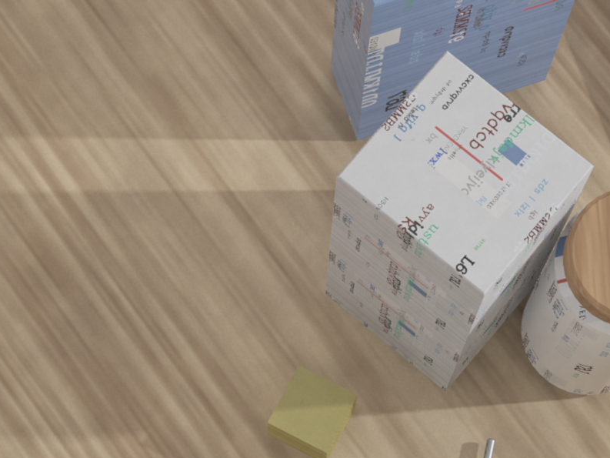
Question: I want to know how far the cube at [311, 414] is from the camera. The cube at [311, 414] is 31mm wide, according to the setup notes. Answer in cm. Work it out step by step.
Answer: True span = 3.1 cm (as stated)
Edges: (281, 398), (342, 430)
Apparent span = sqrt((342 - 281)^2 + (430 - 398)^2) = 69 px
Focal length ≈ 2020 px
Depth = focal length * true span / apparent span = 2020 * 3.1 / 69 = 90.8 cm
